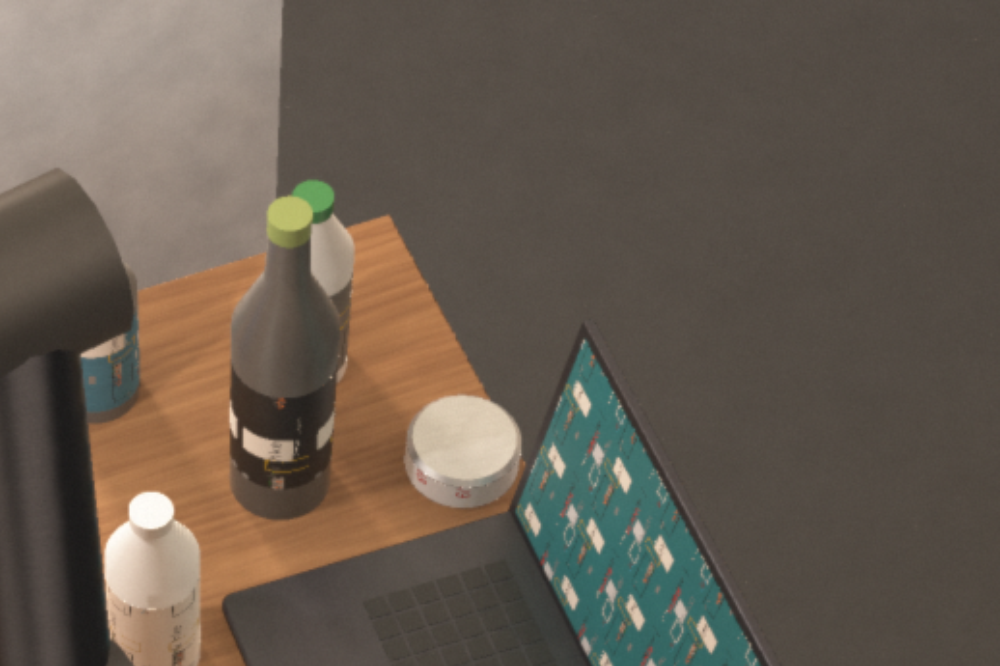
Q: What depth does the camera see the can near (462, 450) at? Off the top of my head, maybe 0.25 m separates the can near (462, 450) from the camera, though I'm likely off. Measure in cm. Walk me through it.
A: True size ≈ 8.4 cm
Edge pixels: (406, 451), (520, 451)
Size in the image = 520 − 406 = 114 px
Focal length ≈ 2850 px
Depth = focal length × true size / size in the image = 2850 × 8.4 / 114 = 210.0 cm
